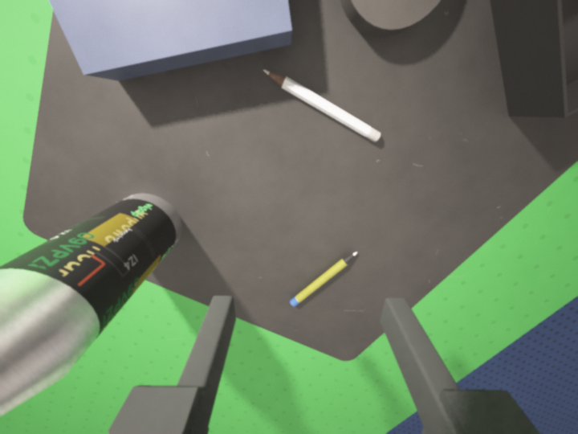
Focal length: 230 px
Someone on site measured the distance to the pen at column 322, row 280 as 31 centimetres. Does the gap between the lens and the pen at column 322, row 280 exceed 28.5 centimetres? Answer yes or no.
yes

